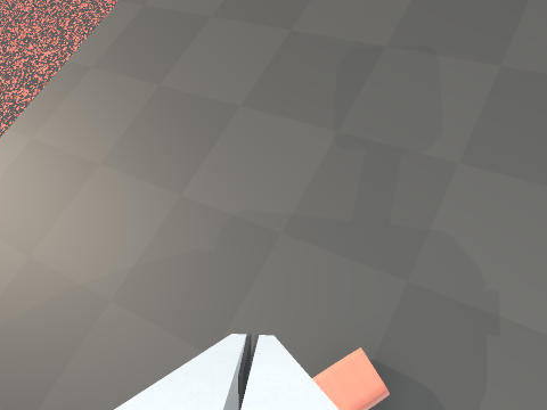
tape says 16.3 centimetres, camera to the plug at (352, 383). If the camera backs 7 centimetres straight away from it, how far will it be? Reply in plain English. That comes to 23.3 centimetres.
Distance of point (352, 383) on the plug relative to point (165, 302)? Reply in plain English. 9.2 centimetres
